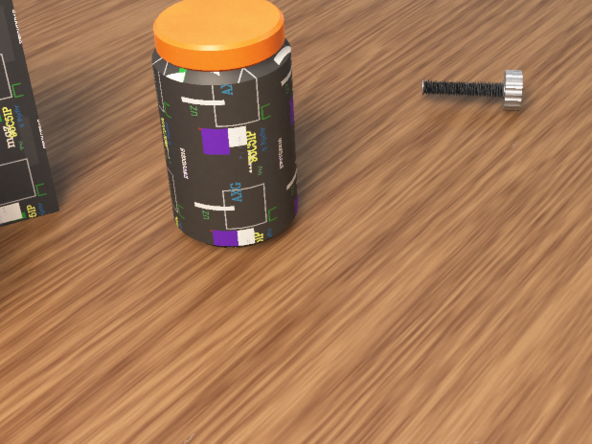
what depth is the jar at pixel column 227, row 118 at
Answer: 19.1 inches.
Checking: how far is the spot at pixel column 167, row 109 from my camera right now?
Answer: 19.6 inches.
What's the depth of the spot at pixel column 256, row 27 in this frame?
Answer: 18.9 inches.
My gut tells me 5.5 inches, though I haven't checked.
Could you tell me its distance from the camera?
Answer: 18.9 inches.
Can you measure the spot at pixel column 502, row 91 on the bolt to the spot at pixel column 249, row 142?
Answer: 9.2 inches.
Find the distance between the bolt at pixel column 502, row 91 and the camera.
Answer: 25.6 inches.
